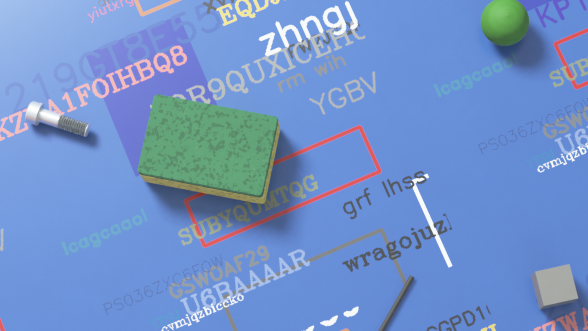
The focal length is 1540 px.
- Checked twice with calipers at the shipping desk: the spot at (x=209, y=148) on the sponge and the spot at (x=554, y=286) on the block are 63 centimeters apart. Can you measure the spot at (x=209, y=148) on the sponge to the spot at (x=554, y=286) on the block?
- 63 centimeters
